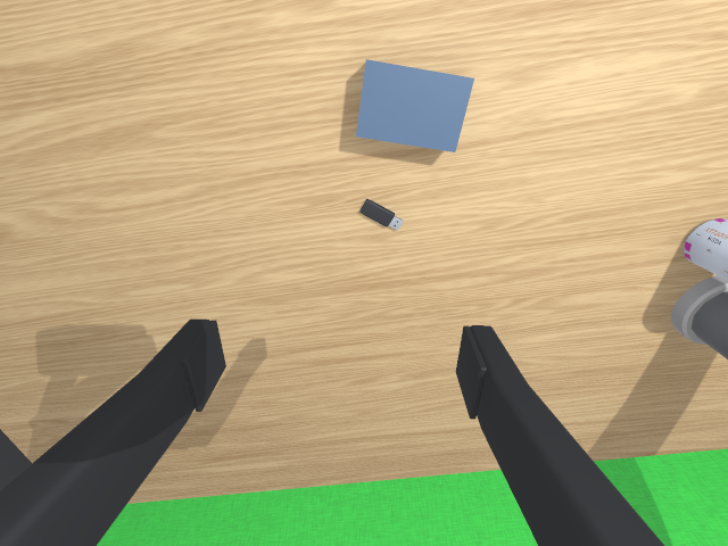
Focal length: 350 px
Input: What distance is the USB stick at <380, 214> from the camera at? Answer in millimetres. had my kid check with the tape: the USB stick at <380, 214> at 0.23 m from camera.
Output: 230 mm
